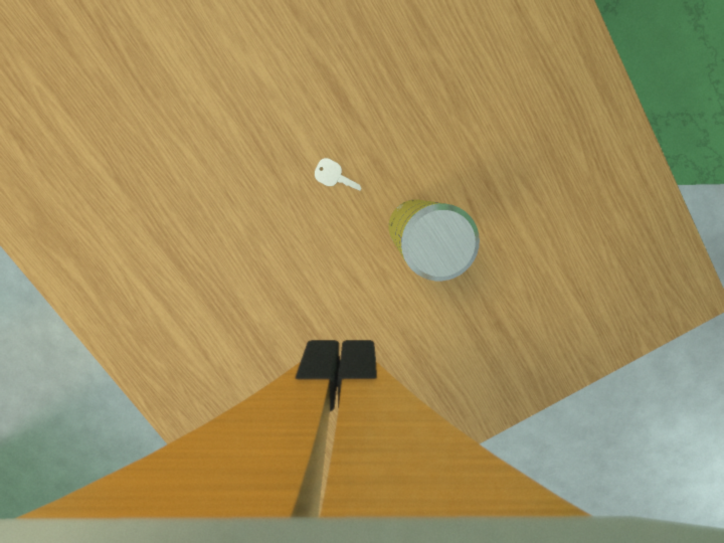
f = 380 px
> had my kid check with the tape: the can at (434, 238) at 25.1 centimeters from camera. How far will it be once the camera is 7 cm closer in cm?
18.1 cm
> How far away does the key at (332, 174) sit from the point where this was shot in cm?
around 36.9 cm
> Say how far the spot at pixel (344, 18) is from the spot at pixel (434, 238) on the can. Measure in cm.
around 23.7 cm
